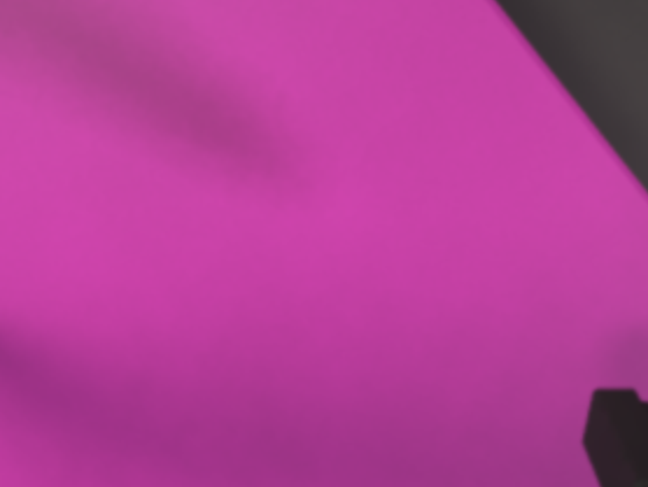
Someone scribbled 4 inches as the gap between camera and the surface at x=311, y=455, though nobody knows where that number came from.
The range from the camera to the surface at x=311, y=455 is 6 inches.
